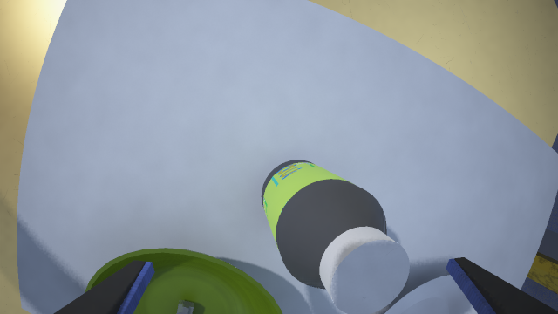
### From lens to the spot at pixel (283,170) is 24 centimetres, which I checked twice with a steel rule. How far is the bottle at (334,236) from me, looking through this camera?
13.4 centimetres

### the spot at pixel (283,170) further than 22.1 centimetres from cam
yes

